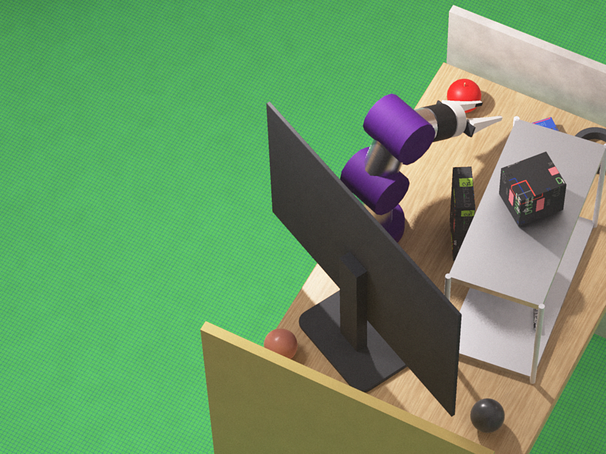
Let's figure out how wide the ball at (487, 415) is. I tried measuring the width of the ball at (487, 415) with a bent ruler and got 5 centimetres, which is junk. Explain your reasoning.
Depth ≈ 438.9 cm
Endpoints: (472, 408), (502, 423)
Size in the image = √((502 - 472)² + (423 - 408)²) = 34 px
Focal length ≈ 2300 px
Physical size = depth · size in the image / focal length = 438.9 · 34 / 2300 = 6.5 cm
